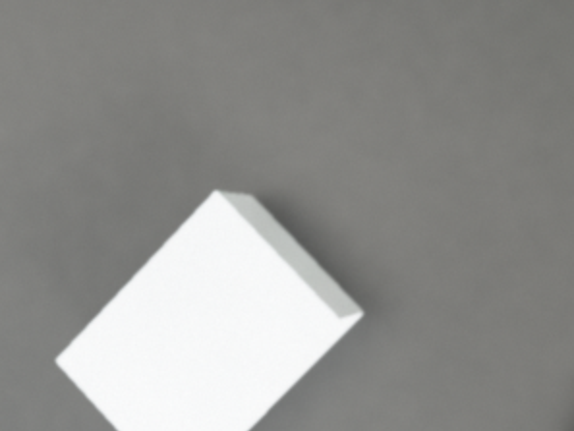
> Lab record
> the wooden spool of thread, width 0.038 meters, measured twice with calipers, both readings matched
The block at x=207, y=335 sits 0.219 meters from the camera.
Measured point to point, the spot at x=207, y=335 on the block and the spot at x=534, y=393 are 0.073 meters apart.
